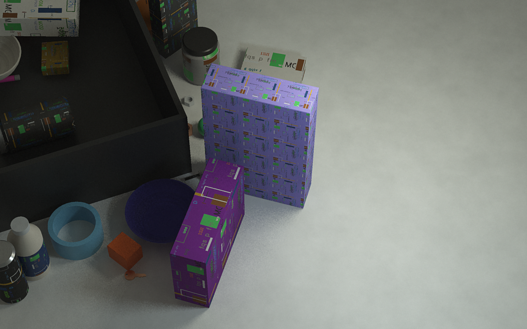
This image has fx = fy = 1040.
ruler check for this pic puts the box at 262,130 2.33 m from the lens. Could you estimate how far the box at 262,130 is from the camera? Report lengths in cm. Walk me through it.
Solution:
Distance ≈ 233.0 cm (as stated)
Answer: 233.0 cm
